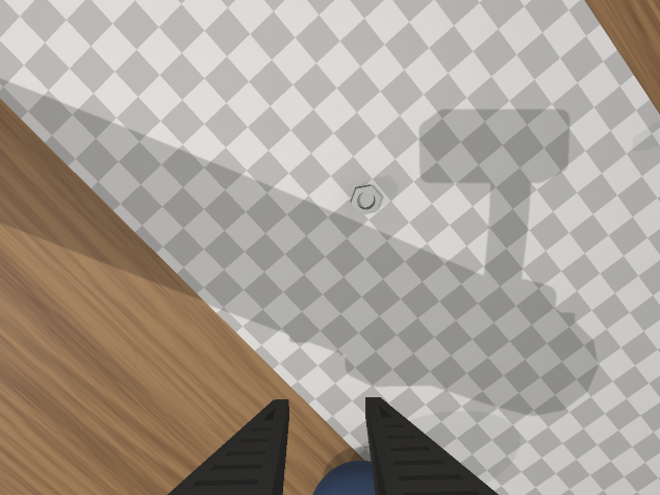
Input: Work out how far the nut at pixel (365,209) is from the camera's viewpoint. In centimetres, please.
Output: 22.5 cm
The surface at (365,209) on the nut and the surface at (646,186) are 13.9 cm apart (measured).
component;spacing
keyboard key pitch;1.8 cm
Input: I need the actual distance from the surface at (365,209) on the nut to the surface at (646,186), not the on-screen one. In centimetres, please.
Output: 13.9 cm
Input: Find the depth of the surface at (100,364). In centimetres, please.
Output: 25.2 cm
